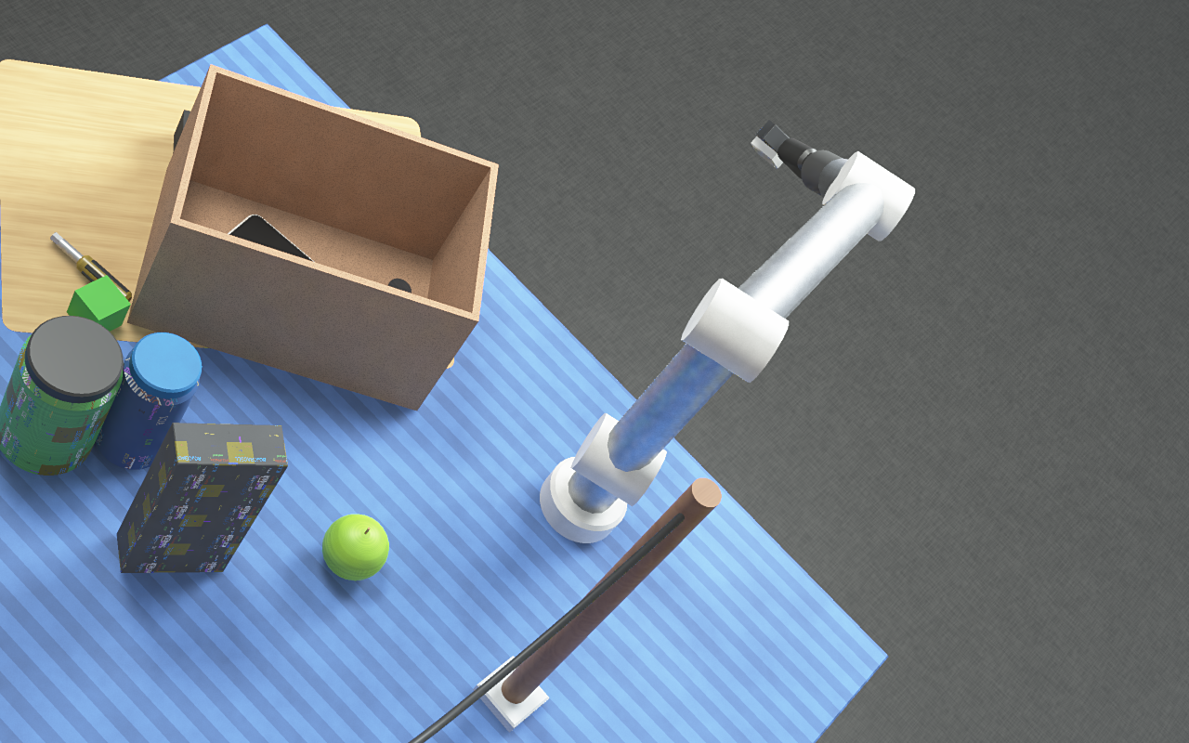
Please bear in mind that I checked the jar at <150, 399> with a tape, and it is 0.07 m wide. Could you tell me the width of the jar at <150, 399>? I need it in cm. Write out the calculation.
Real span = 7.0 cm (from the question)
Answer: 7.0 cm
